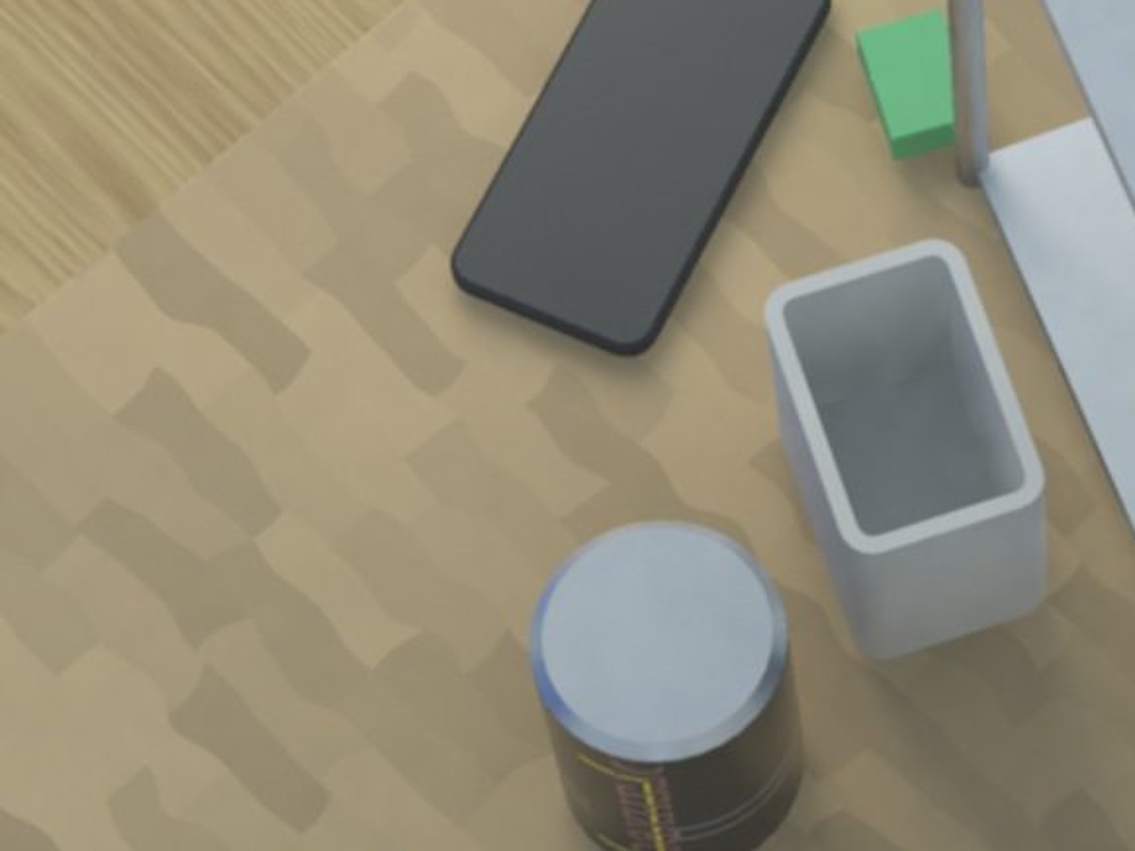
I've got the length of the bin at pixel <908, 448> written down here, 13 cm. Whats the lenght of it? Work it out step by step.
Physical size = 13.0 cm (from the question)
No estimate is needed, so the answer is 13.0 cm.
